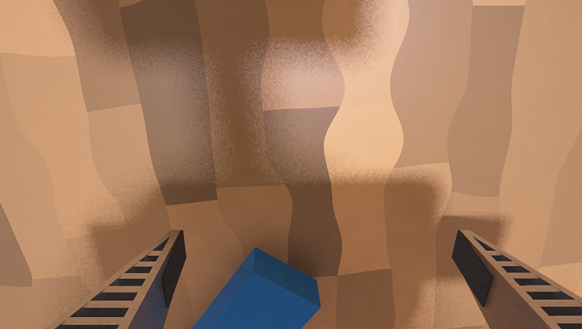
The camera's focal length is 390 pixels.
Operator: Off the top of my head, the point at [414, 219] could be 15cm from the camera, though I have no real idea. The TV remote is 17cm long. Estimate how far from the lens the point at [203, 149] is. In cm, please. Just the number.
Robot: 10.3
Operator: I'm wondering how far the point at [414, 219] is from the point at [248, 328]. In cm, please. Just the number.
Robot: 5.7
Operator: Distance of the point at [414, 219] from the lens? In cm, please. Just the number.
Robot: 11.4
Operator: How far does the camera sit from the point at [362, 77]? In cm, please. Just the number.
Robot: 9.7
